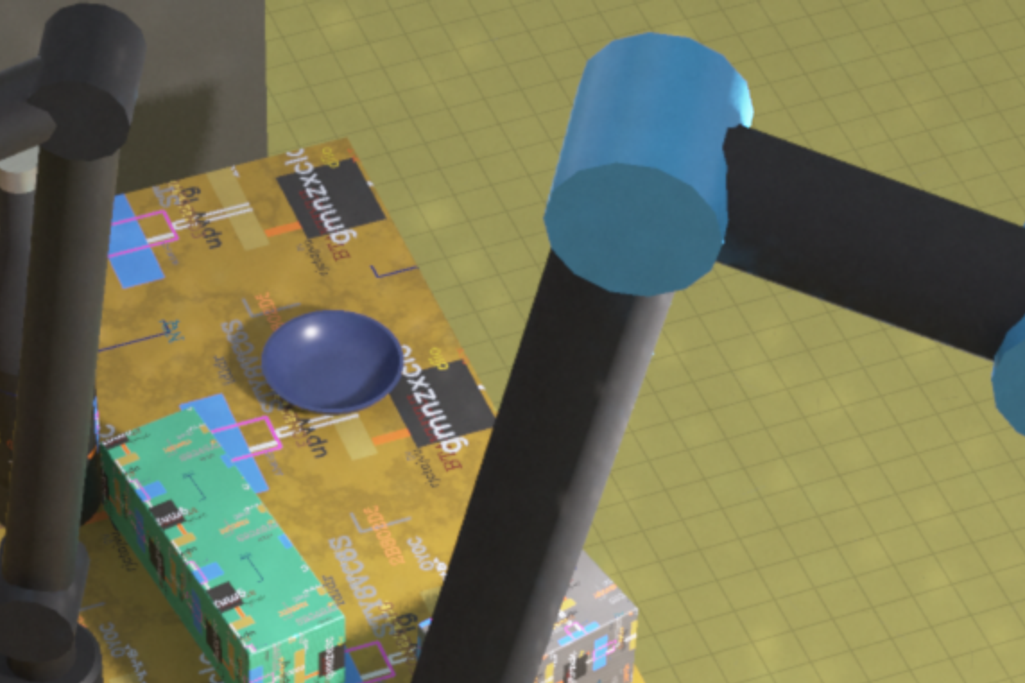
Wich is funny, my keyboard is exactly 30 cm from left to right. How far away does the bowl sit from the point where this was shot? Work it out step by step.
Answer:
True span ~ 9.4 cm
Endpoints: (262, 363), (402, 363)
Apparent span = 402 - 262 = 140 px
Focal length ~ 4330 px
Distance = focal length * true span / apparent span = 4330 * 9.4 / 140 = 290.7 cm
